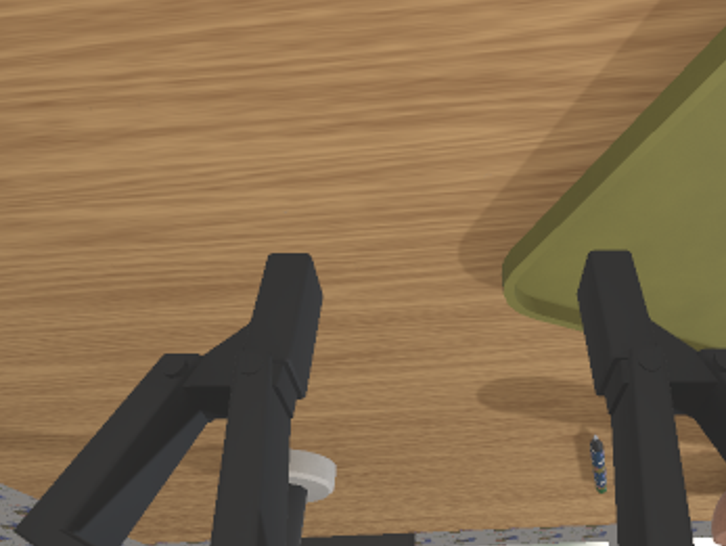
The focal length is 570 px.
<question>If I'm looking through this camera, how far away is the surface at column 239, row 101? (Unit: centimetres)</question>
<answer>20.4 cm</answer>
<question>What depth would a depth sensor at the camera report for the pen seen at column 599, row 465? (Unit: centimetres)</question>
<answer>47.6 cm</answer>
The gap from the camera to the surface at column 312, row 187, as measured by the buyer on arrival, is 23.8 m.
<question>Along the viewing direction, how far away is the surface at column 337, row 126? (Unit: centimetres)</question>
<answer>20.9 cm</answer>
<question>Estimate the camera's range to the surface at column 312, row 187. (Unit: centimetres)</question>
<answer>About 23.8 cm, going by the photo. Is 23.8 m a typo?</answer>
